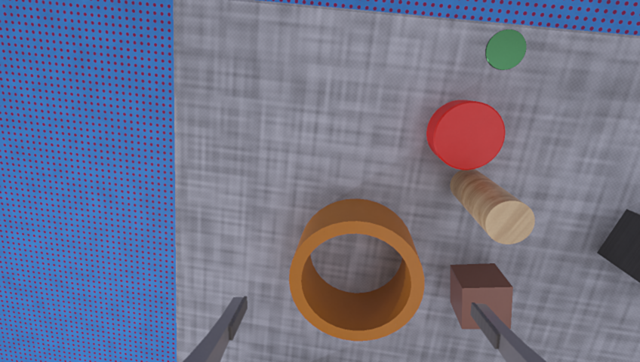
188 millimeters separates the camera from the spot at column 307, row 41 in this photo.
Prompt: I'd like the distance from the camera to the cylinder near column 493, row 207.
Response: approximately 143 millimeters

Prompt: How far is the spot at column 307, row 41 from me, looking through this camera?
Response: 188 millimeters

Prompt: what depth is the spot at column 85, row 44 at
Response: approximately 725 millimeters

